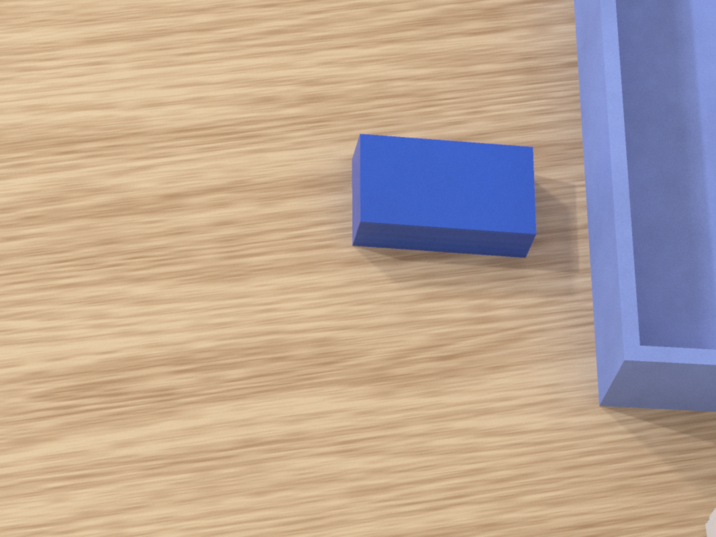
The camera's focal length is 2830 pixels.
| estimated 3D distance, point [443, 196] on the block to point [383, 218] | 2.8 cm. |
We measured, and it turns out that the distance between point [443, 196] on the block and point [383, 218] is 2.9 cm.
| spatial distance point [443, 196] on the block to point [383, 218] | 2.9 cm. |
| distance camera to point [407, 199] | 120.7 cm. |
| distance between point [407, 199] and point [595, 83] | 10.4 cm. |
